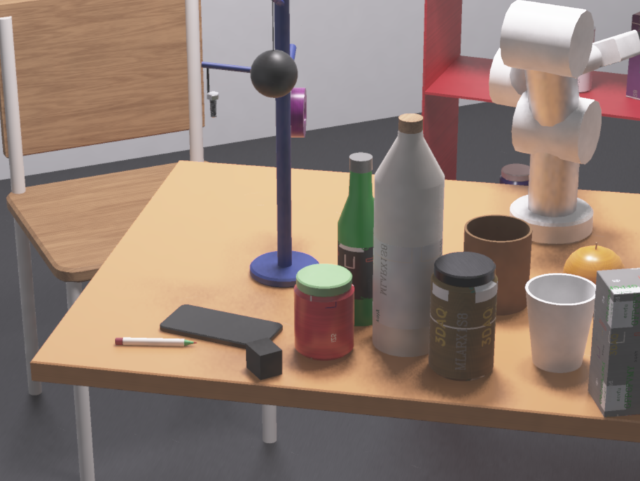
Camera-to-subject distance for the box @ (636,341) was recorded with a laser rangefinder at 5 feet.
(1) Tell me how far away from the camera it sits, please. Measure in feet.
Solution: 5
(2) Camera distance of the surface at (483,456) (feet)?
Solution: 8.3
